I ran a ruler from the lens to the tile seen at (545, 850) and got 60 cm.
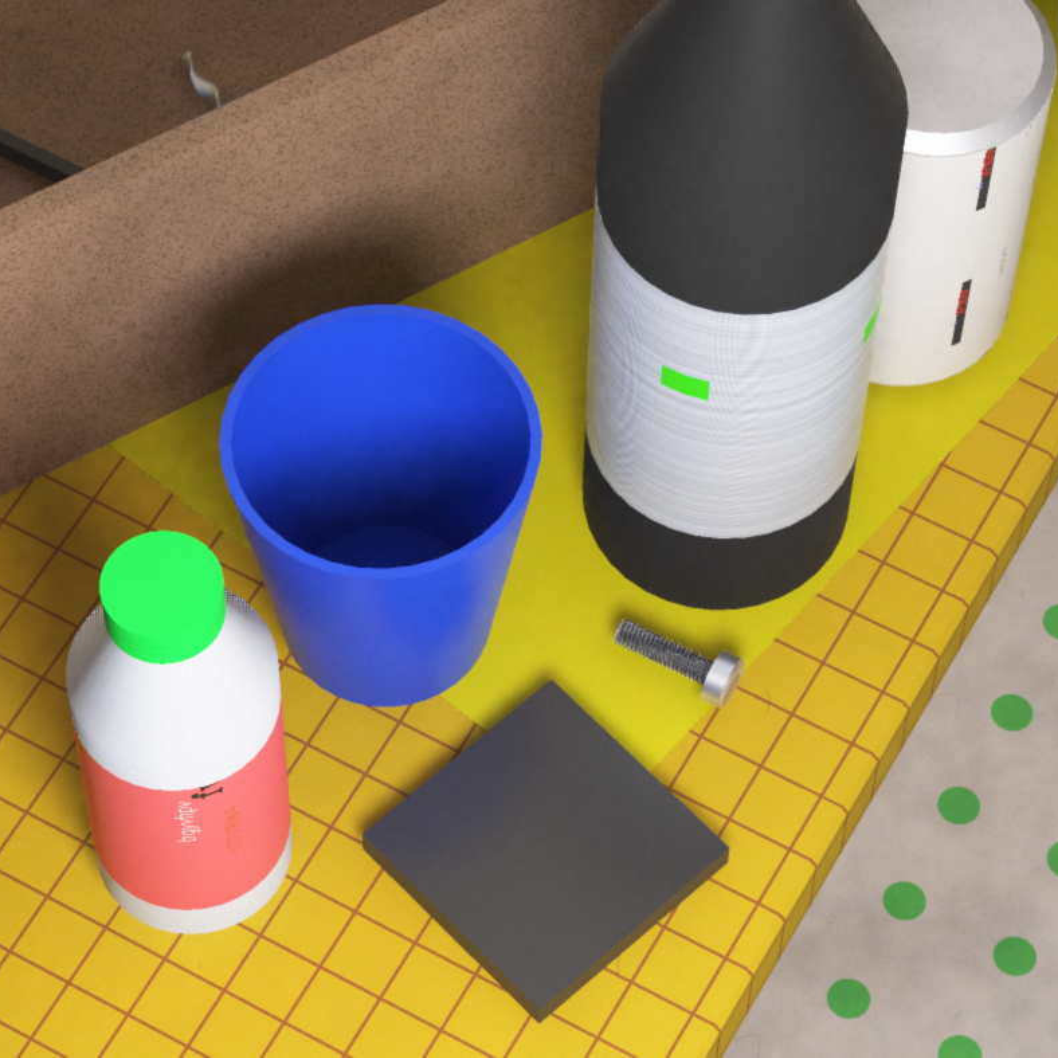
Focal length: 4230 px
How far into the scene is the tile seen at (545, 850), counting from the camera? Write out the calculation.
Depth = 60.0 cm, as given
So the depth is 60.0 cm.
